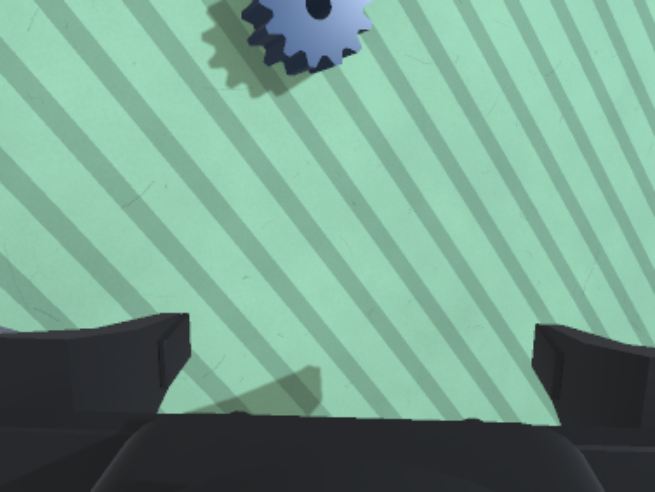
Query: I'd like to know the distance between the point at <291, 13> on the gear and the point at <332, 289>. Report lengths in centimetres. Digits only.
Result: 8.6
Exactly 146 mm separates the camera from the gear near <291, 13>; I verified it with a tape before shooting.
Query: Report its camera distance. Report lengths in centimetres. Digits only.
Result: 14.6
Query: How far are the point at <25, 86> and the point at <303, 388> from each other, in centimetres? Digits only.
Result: 11.3
